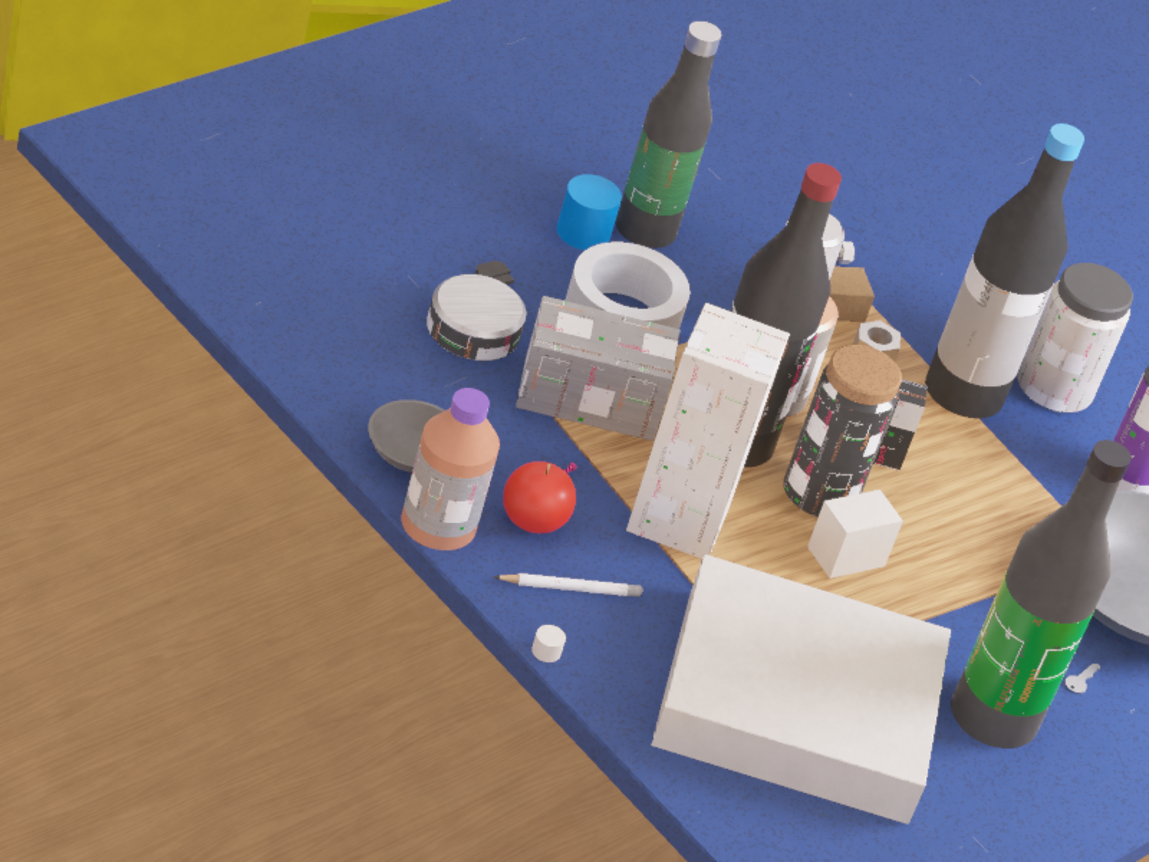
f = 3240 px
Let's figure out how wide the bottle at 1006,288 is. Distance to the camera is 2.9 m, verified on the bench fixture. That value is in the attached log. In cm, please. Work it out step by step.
Depth ≈ 290.0 cm (as stated)
Edge pixels: (974, 254), (1051, 285)
Size in pixels = √((1051 − 974)² + (285 − 254)²) = 83 px
True size = depth × size in pixels / focal length = 290.0 × 83 / 3240 = 7.4 cm
